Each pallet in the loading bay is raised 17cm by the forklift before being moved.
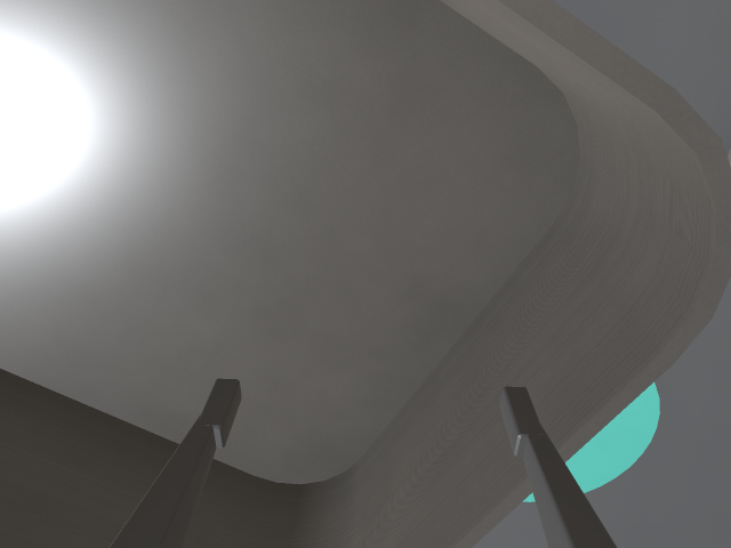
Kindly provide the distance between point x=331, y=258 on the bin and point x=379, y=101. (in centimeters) ~6.3cm
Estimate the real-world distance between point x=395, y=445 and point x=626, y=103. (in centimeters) The distance is about 16.5cm.
